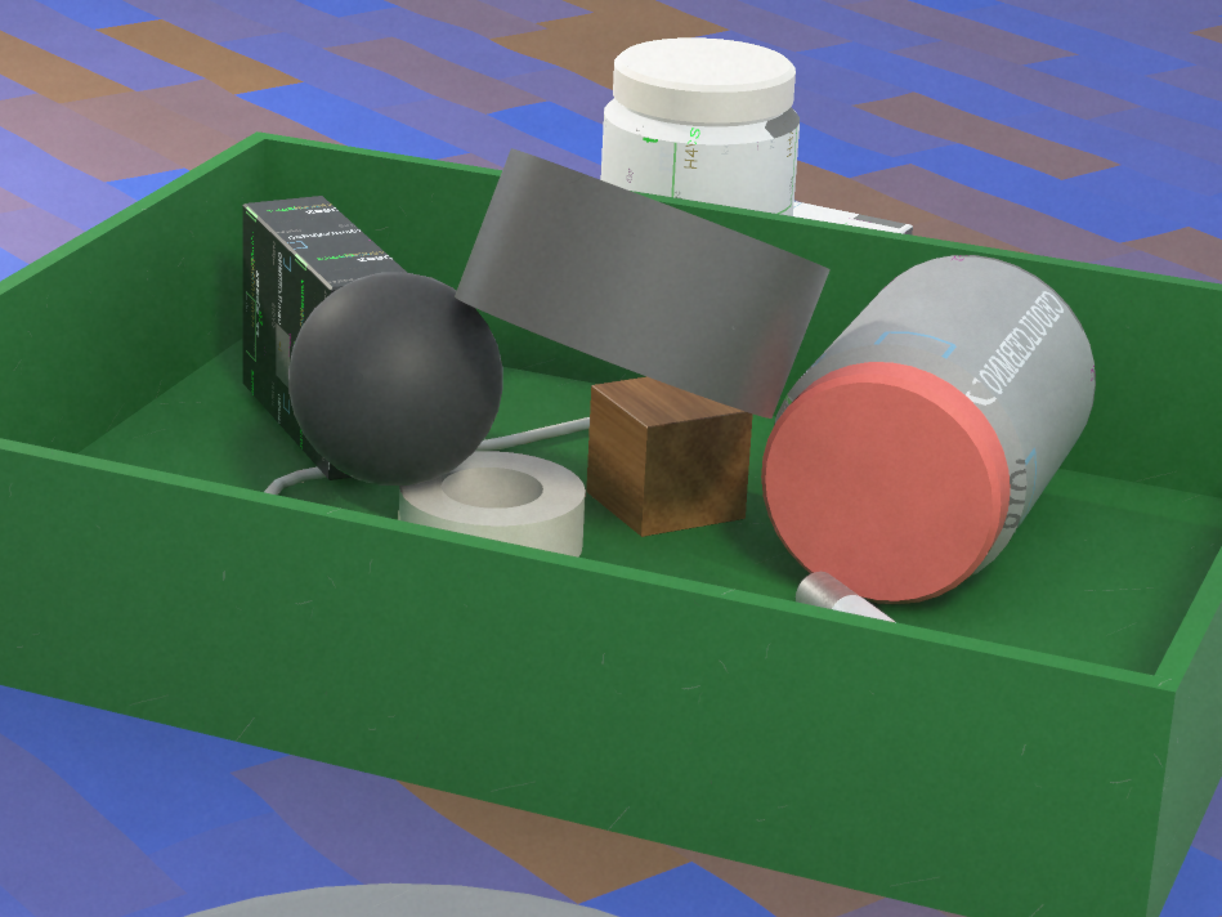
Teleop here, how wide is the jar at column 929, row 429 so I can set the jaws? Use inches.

3.1

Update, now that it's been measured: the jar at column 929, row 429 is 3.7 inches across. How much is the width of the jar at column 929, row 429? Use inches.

3.7

